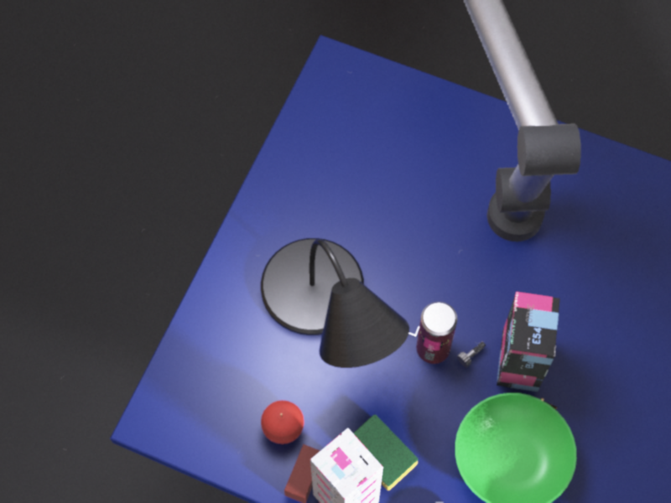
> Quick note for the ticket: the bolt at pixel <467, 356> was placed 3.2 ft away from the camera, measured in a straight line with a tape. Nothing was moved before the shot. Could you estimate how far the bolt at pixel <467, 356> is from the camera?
3.2 ft.
